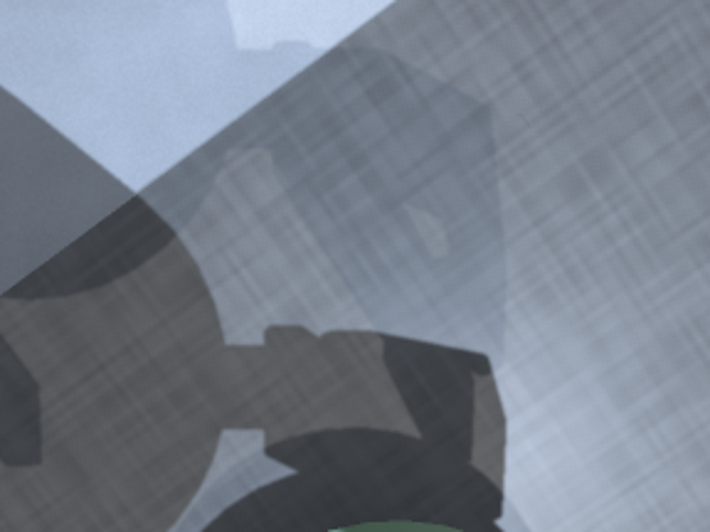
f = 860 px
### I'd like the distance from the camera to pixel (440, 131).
About 8.2 inches.

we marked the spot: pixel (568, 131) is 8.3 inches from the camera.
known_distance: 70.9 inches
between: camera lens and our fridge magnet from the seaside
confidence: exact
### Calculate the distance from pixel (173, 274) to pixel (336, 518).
About 2.8 inches.

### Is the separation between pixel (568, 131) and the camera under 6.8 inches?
No.

